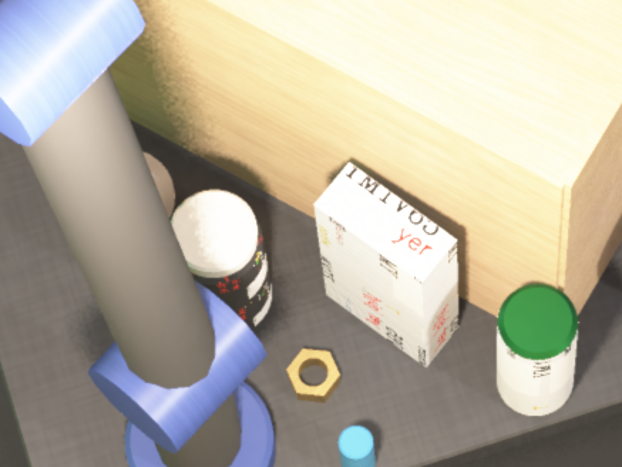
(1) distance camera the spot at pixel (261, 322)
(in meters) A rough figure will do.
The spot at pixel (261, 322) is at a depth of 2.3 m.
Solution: 2.3 m
